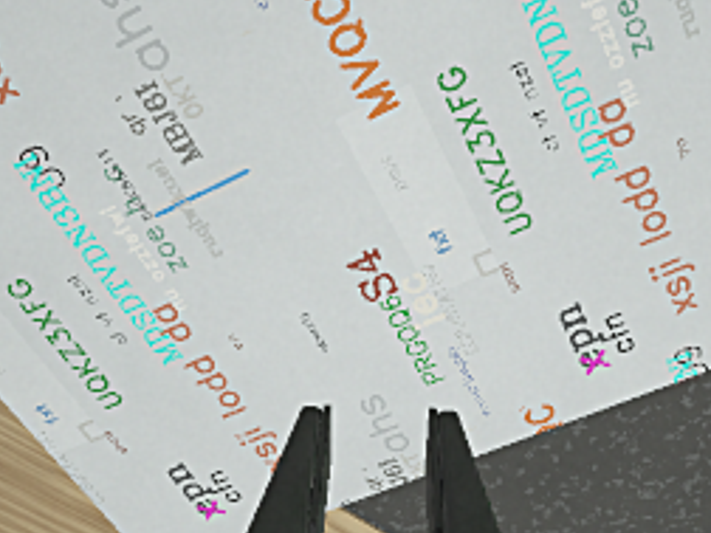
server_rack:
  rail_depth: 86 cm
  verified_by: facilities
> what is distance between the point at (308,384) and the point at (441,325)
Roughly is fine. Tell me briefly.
Taking depth into account, the point at (308,384) and the point at (441,325) are 5 cm apart.
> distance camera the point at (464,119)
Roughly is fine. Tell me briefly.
The point at (464,119) sits 24 cm from the camera.
